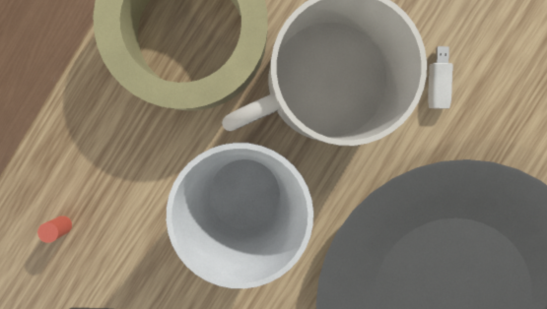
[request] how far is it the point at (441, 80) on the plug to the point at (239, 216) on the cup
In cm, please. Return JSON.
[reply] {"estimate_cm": 17.2}
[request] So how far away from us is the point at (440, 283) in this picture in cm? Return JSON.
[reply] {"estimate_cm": 38.3}
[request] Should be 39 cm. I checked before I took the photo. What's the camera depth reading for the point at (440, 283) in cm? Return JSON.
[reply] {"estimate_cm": 39}
